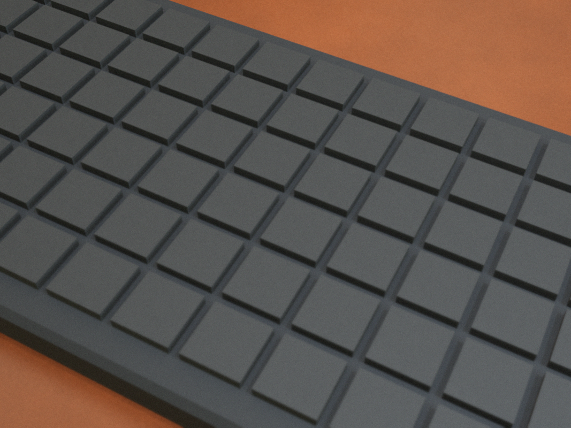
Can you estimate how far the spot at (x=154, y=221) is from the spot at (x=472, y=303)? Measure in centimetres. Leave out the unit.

8.4

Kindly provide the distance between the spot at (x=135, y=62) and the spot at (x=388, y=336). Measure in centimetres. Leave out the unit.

12.2

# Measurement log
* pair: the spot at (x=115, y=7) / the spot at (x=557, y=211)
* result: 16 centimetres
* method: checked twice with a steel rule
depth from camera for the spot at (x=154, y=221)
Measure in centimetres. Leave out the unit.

19.7

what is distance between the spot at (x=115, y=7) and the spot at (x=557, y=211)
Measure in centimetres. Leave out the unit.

16

